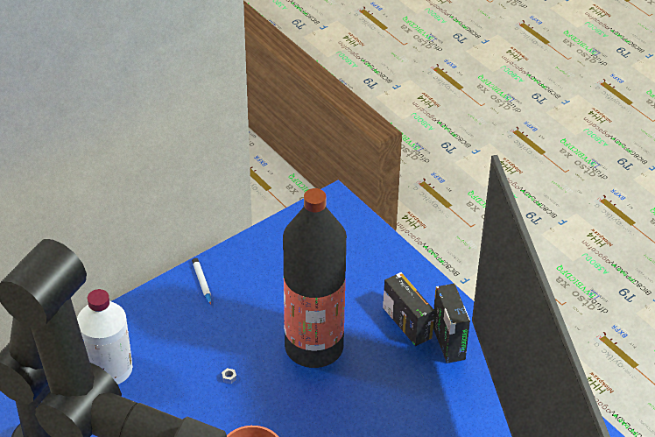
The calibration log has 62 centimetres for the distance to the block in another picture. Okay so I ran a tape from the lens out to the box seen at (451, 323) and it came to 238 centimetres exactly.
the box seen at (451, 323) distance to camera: 238 centimetres
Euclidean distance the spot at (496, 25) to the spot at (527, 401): 256 centimetres
